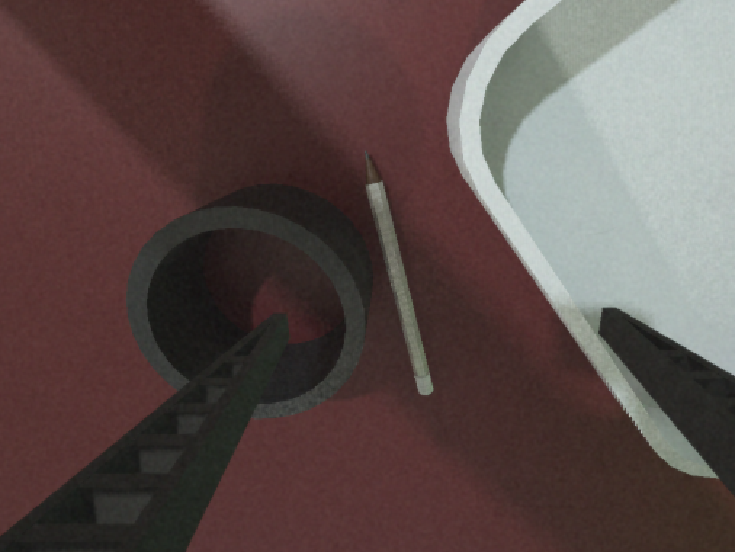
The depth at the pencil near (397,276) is 194 mm.
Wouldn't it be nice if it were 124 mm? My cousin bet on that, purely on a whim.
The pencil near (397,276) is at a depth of 194 mm.
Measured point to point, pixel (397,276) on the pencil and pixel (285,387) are 70 mm apart.
